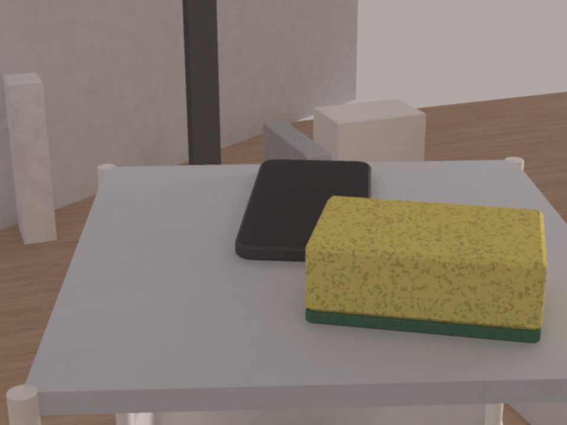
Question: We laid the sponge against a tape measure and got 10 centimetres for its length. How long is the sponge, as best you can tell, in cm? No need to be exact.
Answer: 10 centimetres

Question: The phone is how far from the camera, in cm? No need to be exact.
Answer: approx. 56 centimetres

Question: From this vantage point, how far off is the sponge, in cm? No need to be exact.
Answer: approx. 43 centimetres

